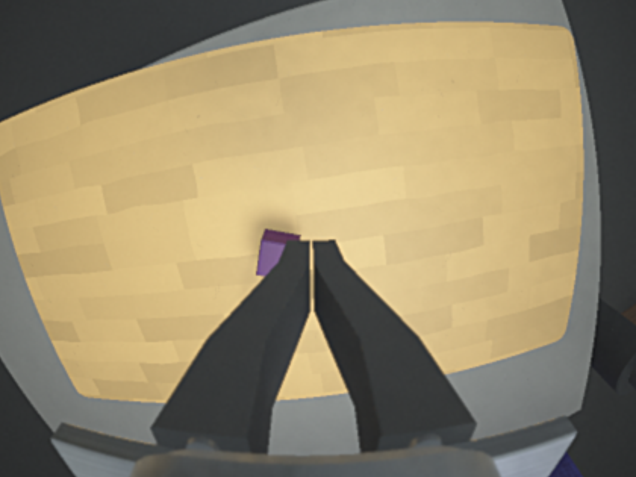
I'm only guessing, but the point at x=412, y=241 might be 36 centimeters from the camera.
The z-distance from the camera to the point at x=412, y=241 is 27 centimeters.
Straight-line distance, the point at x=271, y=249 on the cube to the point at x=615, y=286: 163 centimeters.
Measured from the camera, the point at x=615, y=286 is 117 centimeters away.
